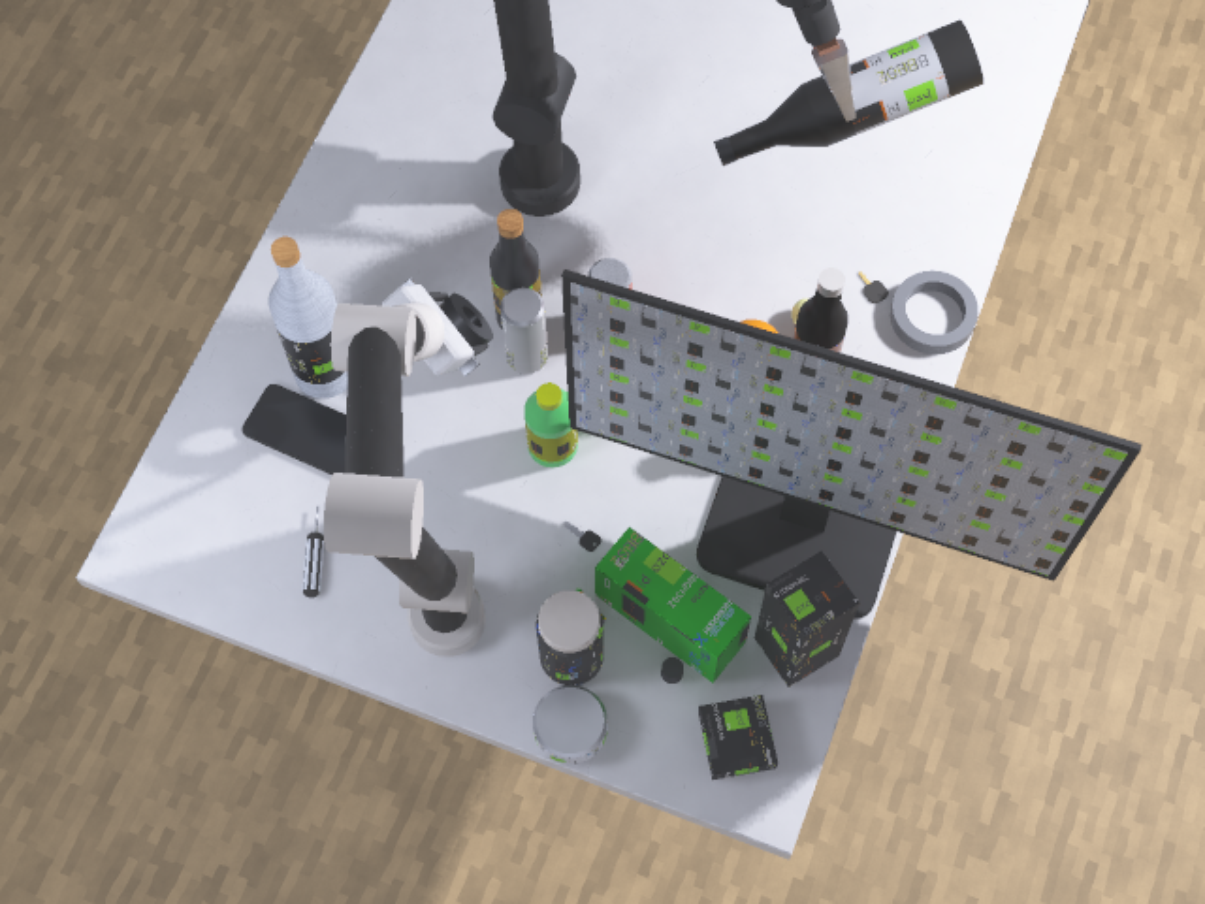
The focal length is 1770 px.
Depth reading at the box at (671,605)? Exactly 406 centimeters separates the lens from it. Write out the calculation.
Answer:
Depth = 406.0 cm (from the question)
No estimate is needed, so the answer is 406.0 cm.
